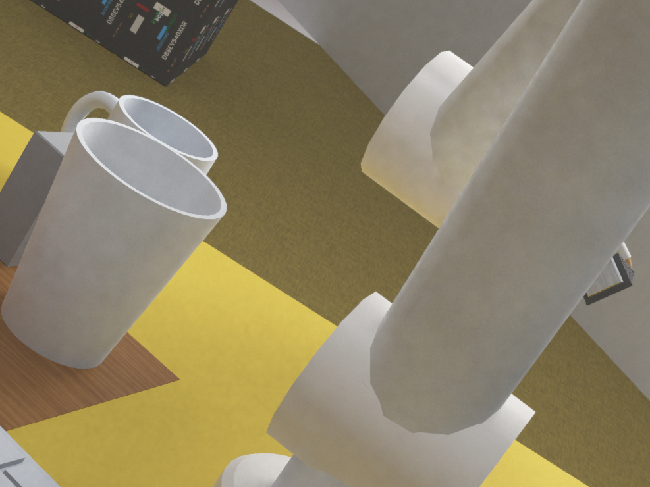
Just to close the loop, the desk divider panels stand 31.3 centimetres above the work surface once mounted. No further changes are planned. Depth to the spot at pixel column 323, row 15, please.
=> 515 centimetres
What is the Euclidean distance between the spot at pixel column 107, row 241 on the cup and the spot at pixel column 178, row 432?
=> 10.9 centimetres
